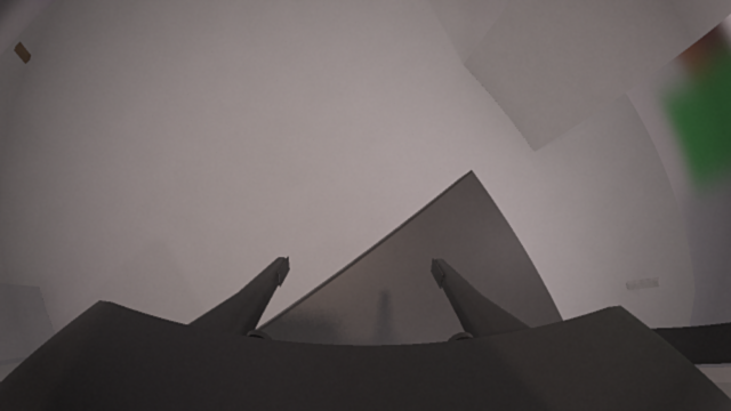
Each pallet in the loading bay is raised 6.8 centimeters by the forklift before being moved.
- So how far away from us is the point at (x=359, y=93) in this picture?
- ~112.6 centimeters.
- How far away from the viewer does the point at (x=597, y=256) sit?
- ~123.6 centimeters.
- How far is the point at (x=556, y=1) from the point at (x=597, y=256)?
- ~147.9 centimeters.
